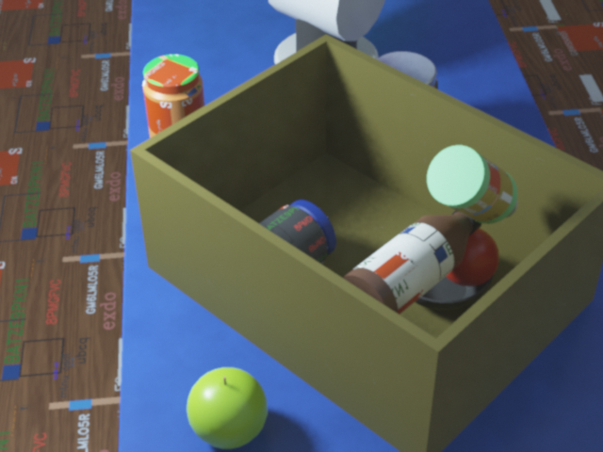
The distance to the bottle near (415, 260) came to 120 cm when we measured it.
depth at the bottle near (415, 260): 120 cm
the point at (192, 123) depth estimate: 133 cm
